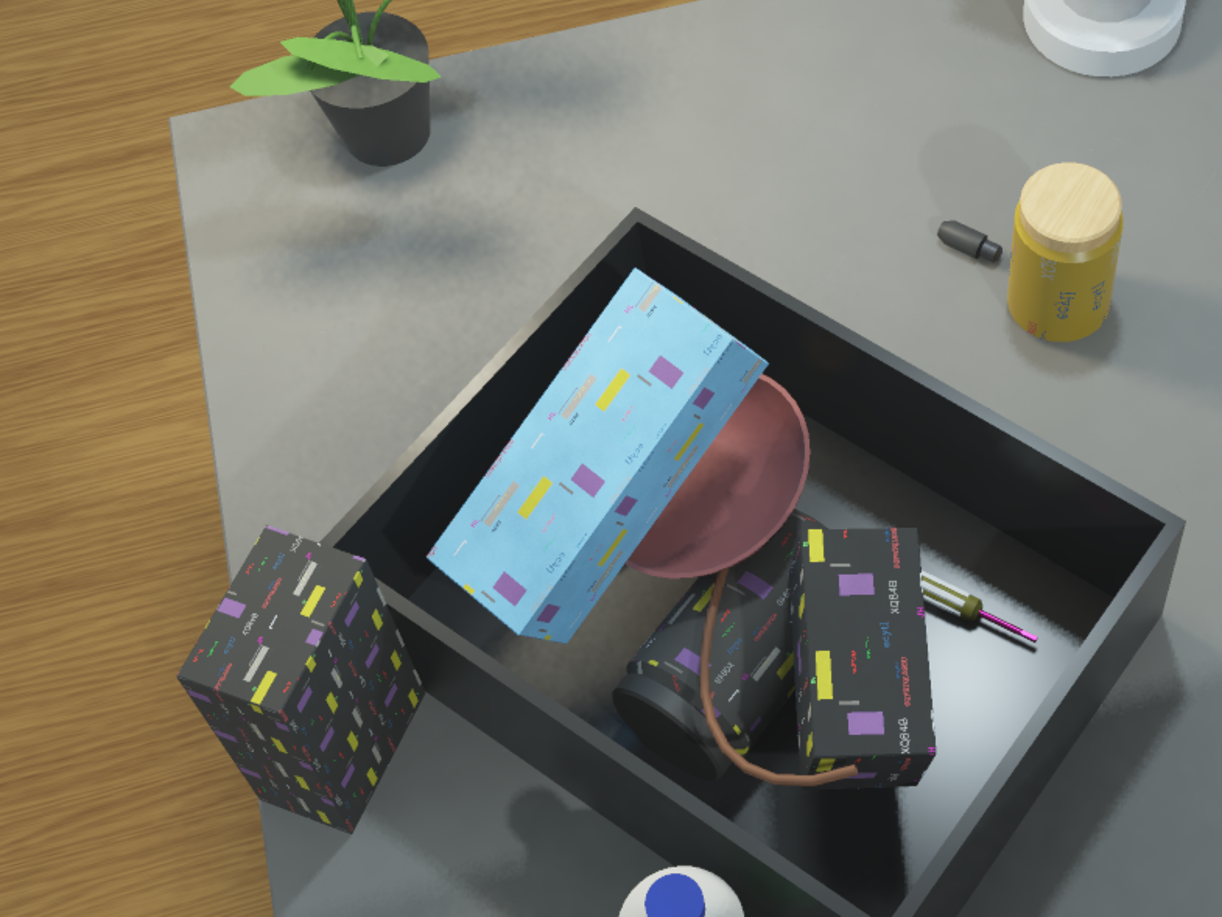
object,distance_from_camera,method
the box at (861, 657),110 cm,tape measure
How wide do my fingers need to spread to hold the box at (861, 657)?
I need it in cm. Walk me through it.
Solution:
Distance = 110.0 cm (your figure)
Edges: (793, 661), (927, 654)
Span in the image = √((927 - 793)² + (661 - 654)²) = 134 px
Focal length ≈ 2060 px
Physical span = distance × span in the image / focal length = 110.0 × 134 / 2060 = 7.2 cm
